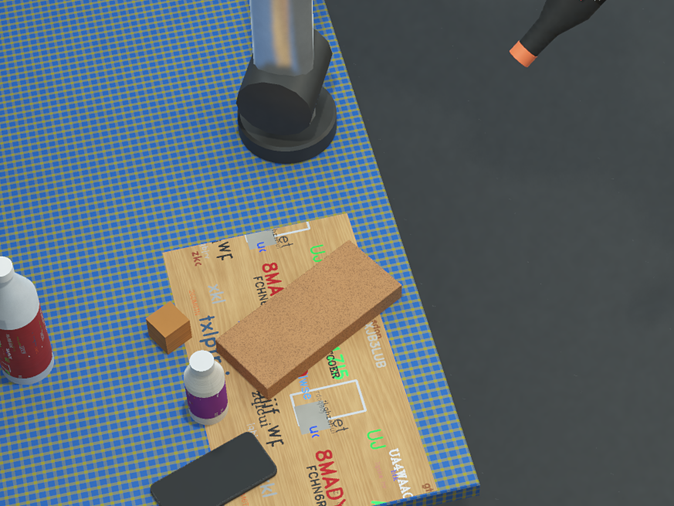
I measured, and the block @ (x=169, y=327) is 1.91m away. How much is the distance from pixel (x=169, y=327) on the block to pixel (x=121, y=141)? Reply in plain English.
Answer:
It comes to 0.3m.
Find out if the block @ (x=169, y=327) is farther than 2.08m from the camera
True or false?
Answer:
false
